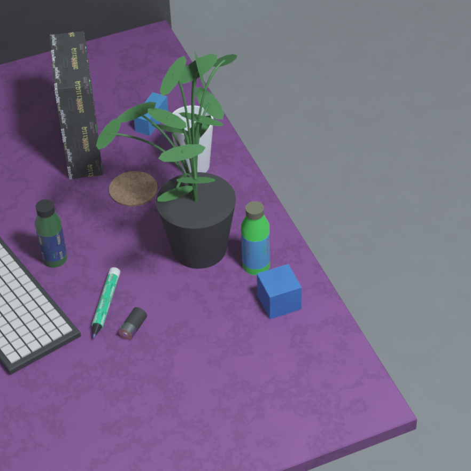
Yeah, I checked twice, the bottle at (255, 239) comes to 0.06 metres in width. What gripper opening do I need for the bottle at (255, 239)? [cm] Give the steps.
True size ≈ 6.0 cm (as stated)
Answer: 6.0 cm
